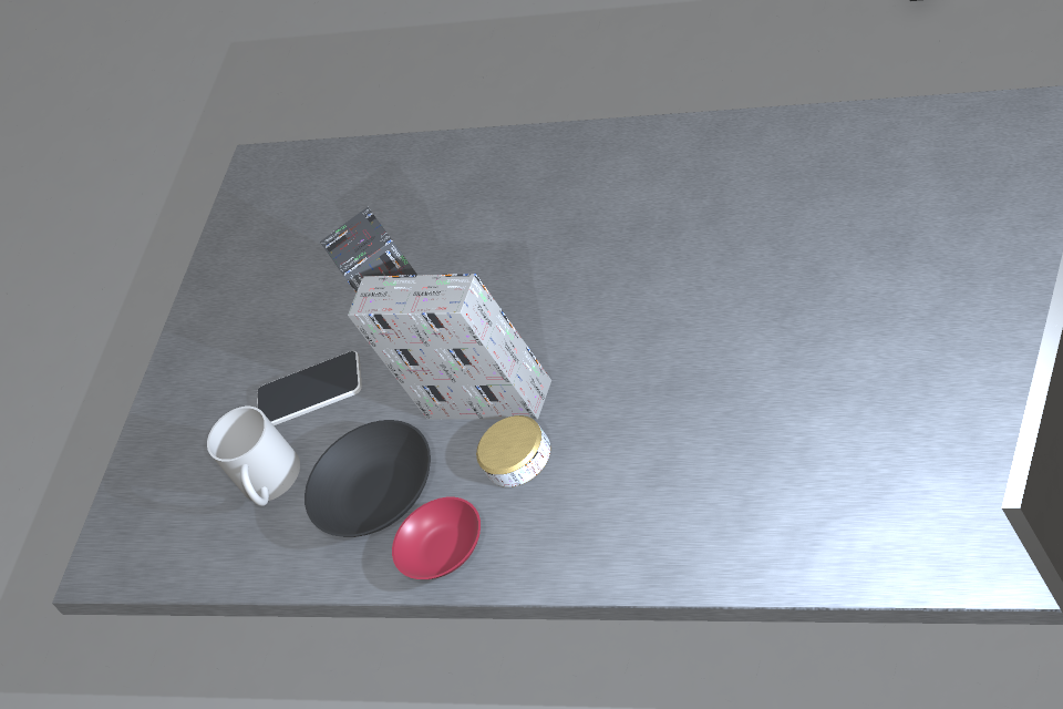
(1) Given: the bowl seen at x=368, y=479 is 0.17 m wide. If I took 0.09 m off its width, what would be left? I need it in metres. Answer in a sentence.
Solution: It works out to 0.08 m.
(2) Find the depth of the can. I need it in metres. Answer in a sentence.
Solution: The can is at a depth of 4.12 m.
